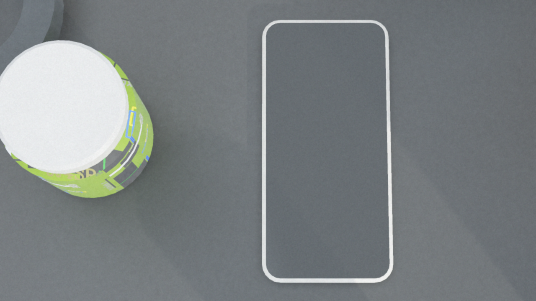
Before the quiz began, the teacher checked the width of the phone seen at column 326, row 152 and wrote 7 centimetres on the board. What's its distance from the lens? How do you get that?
Physical size ≈ 7.0 cm (from the question)
Opposite edges: (262, 151), (390, 151)
Size in the image = 390 − 262 = 128 px
Focal length ≈ 990 px
Distance from the camera = focal length × physical size / size in the image = 990 × 7.0 / 128 = 54.1 cm
